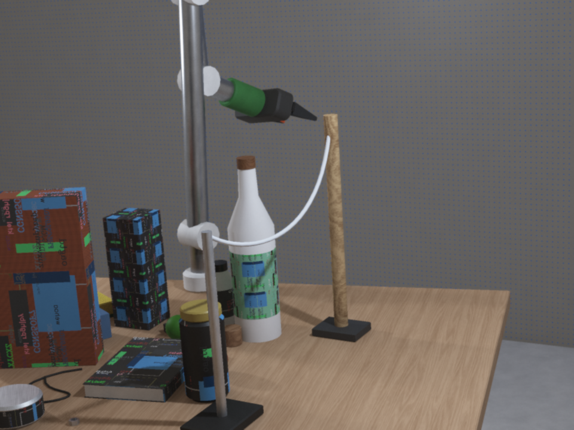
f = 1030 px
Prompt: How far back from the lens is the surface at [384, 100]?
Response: 12.8 ft

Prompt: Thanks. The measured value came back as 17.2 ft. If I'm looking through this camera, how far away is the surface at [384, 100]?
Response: 17.2 ft

